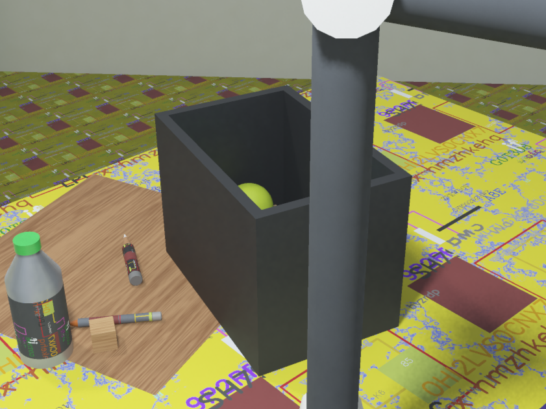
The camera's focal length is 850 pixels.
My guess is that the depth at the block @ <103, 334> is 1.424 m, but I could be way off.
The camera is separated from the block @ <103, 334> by 1.033 m.
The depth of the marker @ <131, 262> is 1.18 m.
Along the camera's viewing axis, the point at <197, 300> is 1.134 m out.
